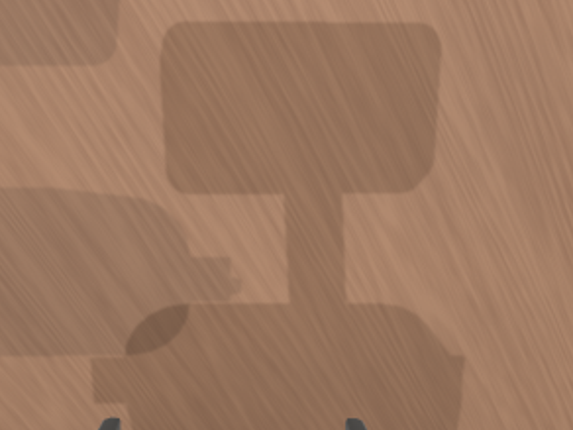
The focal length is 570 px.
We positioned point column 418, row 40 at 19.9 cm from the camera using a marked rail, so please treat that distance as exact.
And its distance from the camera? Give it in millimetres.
You said it's 199 millimeters.
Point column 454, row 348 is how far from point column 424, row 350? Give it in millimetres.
It comes to 12 millimeters.
